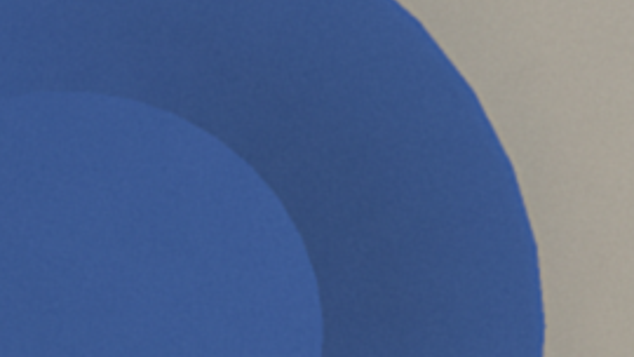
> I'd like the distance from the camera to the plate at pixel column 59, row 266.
184 mm or so.
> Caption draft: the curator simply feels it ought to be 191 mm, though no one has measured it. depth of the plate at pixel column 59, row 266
184 mm or so.
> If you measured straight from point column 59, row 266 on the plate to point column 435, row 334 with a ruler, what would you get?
About 81 mm apart.
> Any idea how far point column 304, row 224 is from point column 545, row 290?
Around 58 mm.
